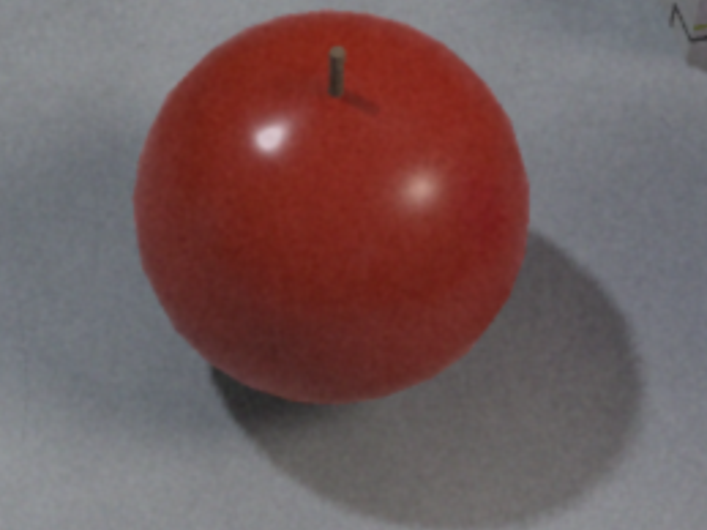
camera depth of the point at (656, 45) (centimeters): 49.2
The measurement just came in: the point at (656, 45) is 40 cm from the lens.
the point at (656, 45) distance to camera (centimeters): 40
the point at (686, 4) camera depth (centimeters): 39.1
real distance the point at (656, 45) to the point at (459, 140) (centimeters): 8.3
